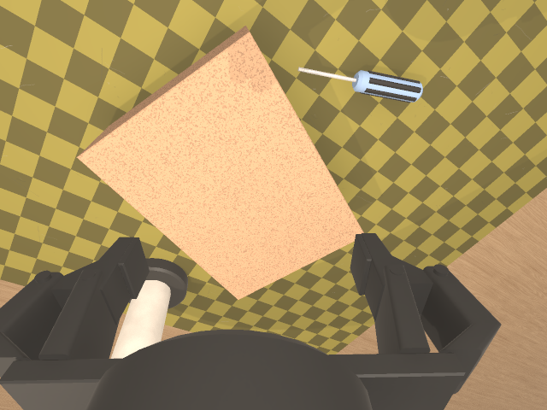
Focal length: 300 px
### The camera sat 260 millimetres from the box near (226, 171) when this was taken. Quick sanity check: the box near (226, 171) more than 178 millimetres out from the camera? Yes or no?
Yes

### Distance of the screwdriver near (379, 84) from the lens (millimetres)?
Roughly 289 millimetres

